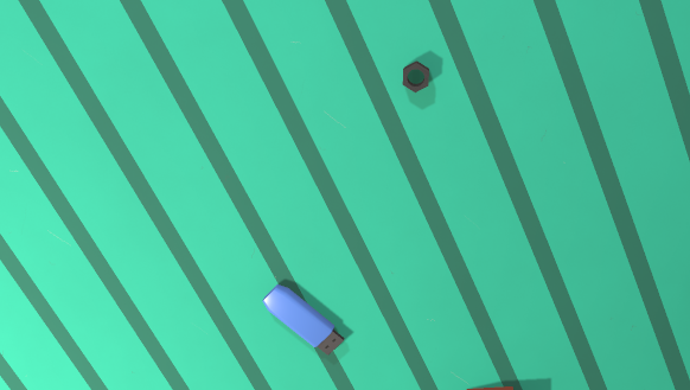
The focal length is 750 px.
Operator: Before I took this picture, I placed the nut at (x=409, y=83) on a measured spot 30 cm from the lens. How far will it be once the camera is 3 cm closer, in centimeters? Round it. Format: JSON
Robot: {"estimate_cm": 27}
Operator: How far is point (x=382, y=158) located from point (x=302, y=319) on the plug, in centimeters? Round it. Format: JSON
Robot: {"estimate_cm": 8}
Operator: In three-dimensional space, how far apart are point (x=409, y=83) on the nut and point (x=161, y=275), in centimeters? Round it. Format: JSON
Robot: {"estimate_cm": 14}
